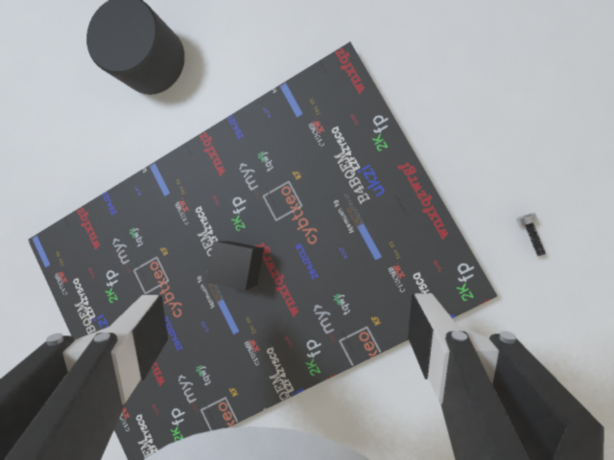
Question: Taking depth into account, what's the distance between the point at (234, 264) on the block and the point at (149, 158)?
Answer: Straight line: 9.9 cm.

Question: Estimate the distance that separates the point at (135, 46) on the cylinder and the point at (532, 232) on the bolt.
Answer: Estimated: 23.4 cm.

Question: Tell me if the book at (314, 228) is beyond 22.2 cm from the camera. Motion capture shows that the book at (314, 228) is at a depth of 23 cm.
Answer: yes

